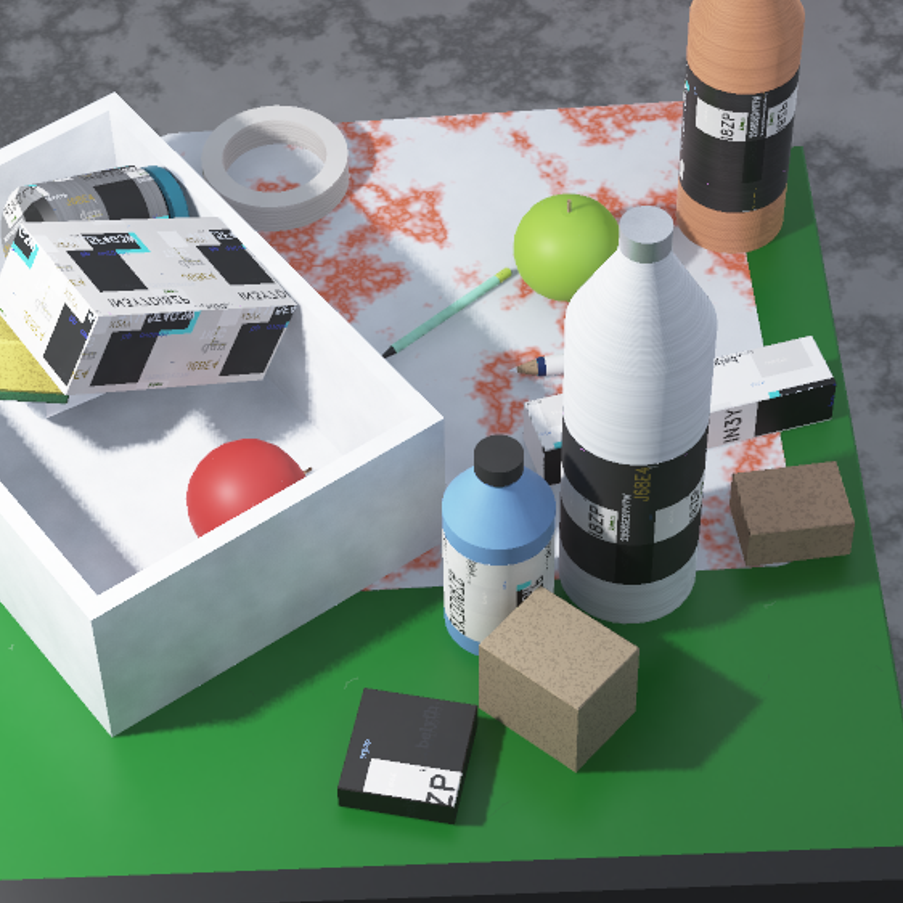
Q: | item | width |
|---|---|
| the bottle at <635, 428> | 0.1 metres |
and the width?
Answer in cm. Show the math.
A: Real span ≈ 10.0 cm (given)
No estimate is needed, so the answer is 10.0 cm.
